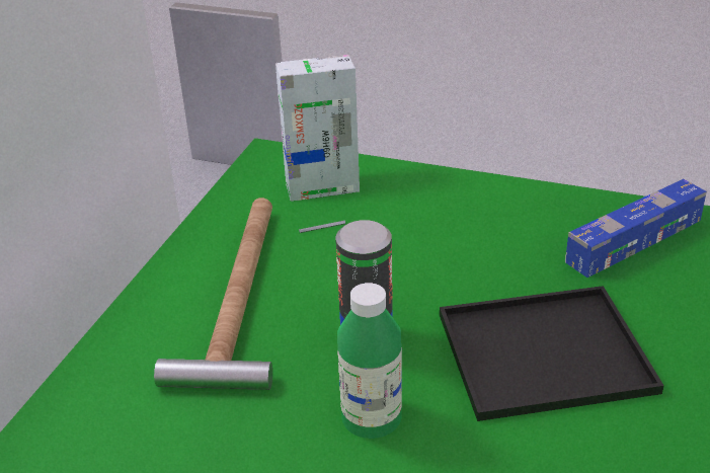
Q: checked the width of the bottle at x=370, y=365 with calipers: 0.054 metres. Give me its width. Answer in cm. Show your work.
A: Physical size ~ 5.4 cm, as given
No estimate is needed, so the answer is 5.4 cm.
